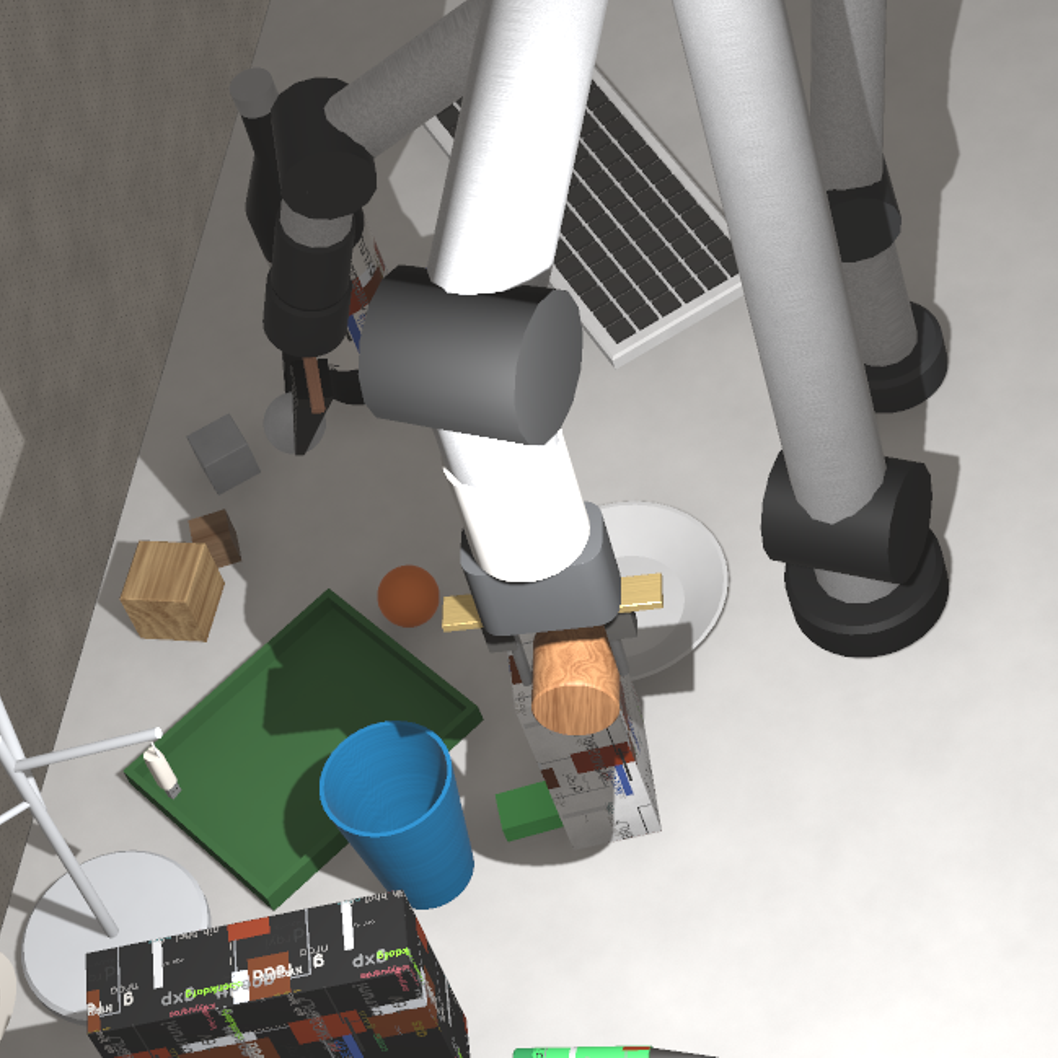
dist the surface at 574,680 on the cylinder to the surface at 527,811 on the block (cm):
42
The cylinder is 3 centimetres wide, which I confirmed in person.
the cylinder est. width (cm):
3
